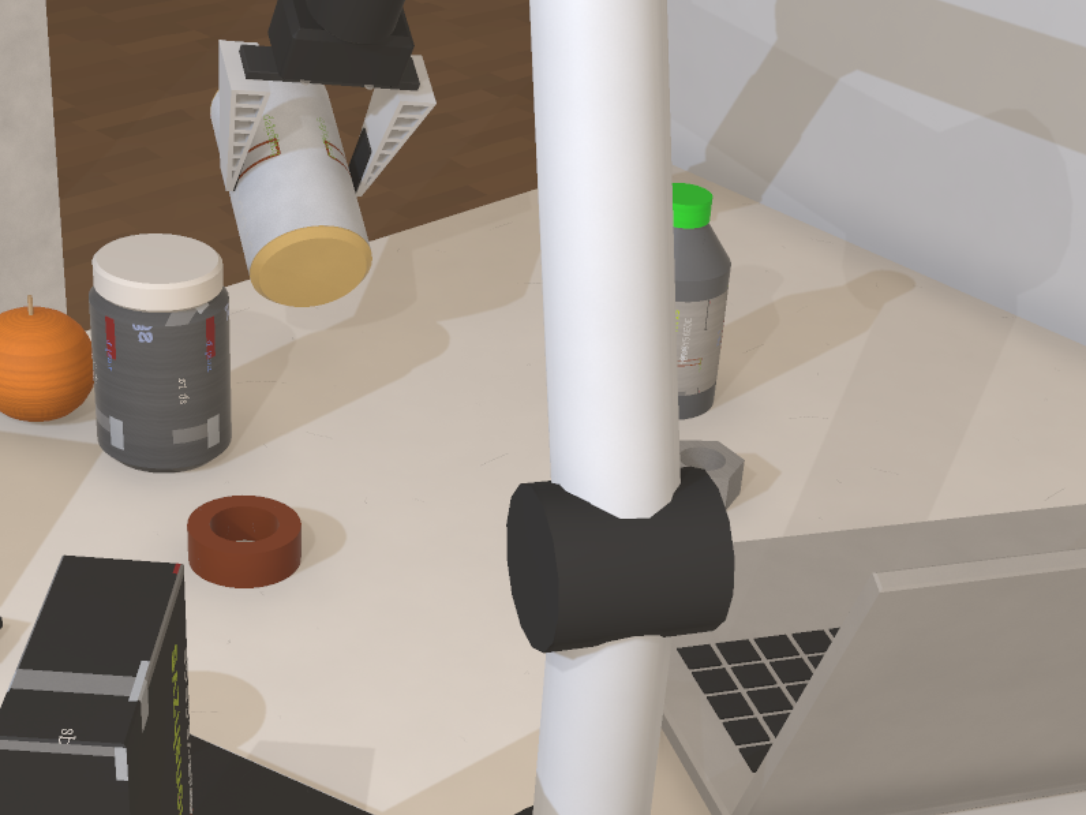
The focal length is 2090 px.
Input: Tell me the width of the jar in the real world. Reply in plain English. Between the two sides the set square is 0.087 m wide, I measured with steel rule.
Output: 0.065 m or so.
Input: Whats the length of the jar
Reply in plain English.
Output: About 0.117 m, I think.
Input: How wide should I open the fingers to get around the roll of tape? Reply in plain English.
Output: About 0.052 m.
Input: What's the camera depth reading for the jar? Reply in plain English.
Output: The camera is 1.007 m from the jar.
